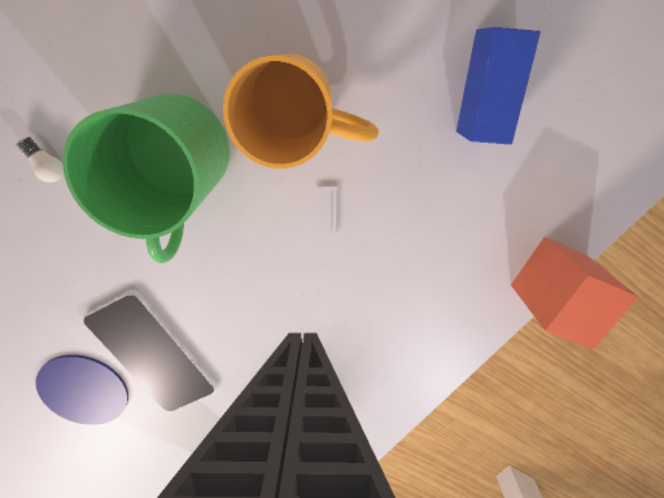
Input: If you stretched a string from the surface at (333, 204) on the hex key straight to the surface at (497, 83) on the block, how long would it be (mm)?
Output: 163
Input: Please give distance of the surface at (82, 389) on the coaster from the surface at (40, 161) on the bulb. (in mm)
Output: 267
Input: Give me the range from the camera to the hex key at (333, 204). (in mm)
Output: 391
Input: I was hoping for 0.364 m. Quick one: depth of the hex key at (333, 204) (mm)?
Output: 391
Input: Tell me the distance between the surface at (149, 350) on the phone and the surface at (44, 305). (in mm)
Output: 115
